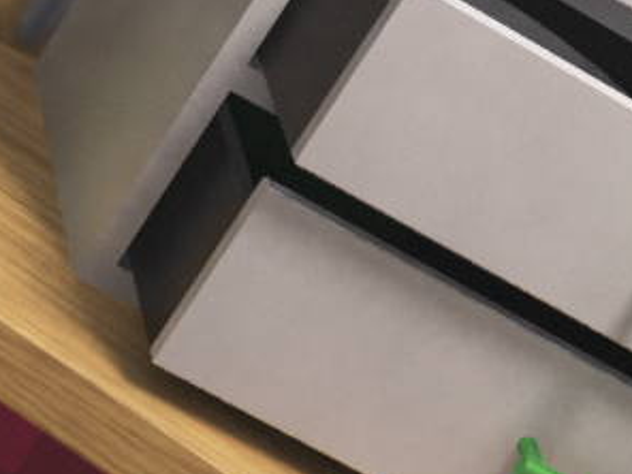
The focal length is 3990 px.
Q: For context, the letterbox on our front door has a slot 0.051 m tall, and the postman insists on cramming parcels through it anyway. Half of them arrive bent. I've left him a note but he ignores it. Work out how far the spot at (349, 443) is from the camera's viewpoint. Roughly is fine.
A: About 1.6 m.
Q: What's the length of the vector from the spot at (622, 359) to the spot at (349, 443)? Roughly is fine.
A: About 0.3 m.
